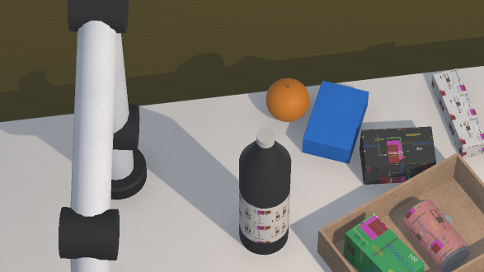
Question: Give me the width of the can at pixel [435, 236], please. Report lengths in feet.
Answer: 0.2

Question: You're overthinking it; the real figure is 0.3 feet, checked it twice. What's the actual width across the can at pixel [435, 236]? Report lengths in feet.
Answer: 0.3

